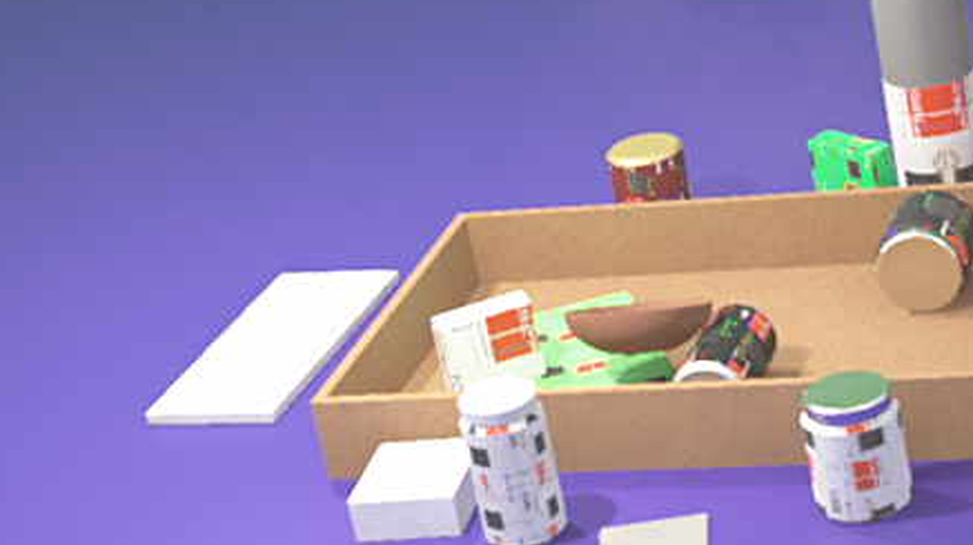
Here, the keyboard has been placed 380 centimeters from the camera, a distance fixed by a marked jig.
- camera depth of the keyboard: 380 centimeters
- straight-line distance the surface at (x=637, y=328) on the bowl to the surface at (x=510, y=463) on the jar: 30 centimeters
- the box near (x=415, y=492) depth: 328 centimeters
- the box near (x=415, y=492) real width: 14 centimeters
